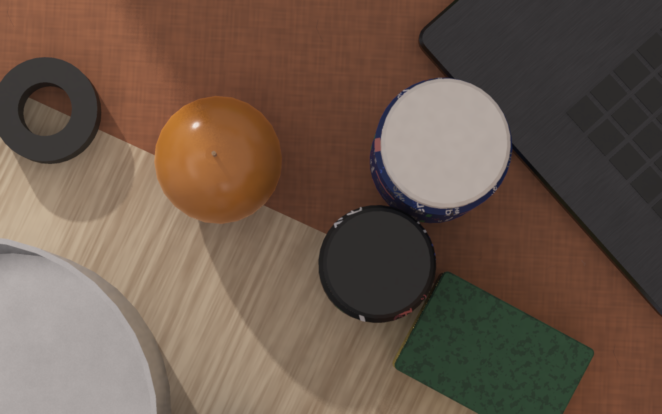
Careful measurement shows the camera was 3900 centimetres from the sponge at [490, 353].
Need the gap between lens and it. I think there's been a mix-up: it looks like 96 centimetres, not 3900 centimetres.
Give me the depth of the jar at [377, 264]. 89.9 centimetres.
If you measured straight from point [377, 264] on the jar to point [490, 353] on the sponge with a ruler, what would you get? 10.5 centimetres.
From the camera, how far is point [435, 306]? 96.1 centimetres.
